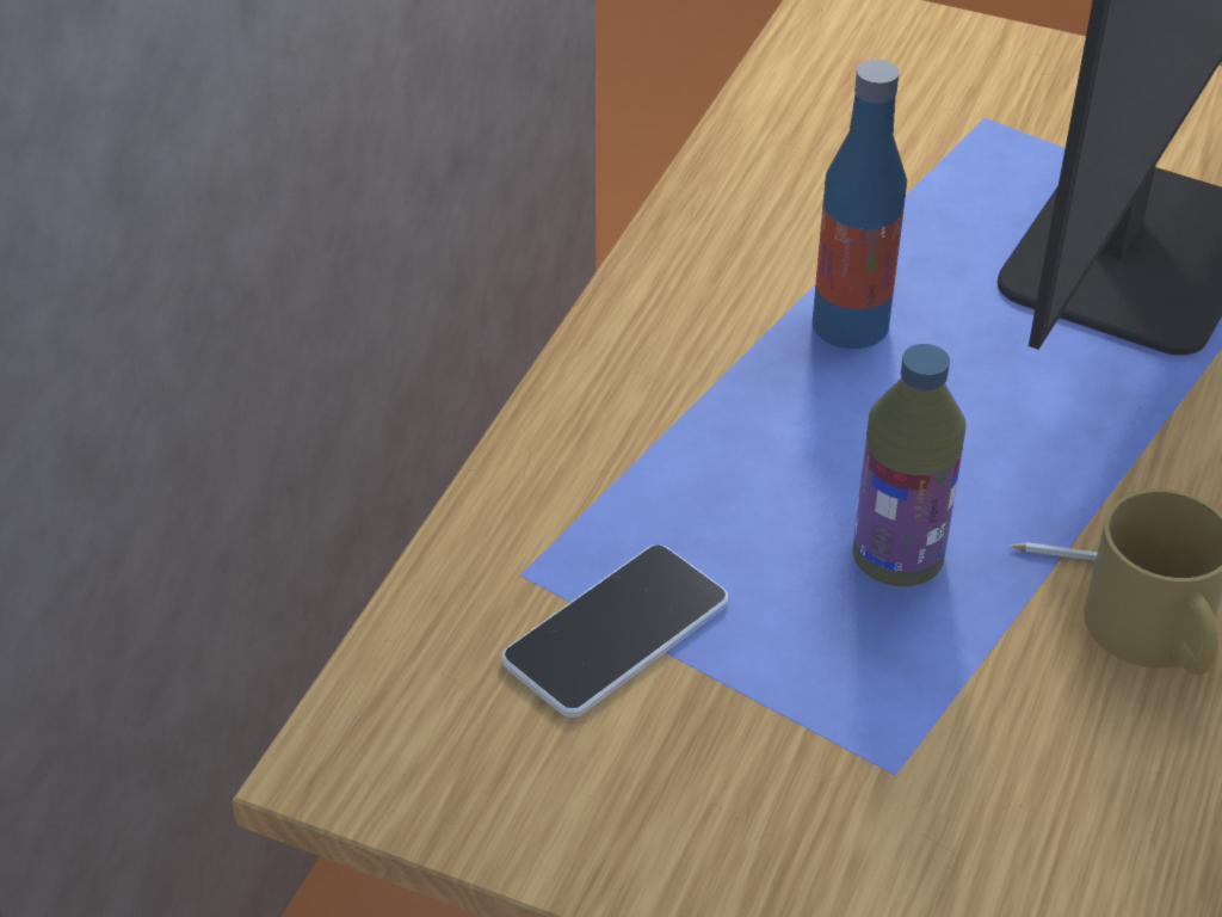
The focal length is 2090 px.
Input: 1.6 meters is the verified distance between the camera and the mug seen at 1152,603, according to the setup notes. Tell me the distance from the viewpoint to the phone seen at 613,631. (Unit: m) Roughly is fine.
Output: about 1.7 meters
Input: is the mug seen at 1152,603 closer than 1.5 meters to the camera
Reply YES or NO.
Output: NO
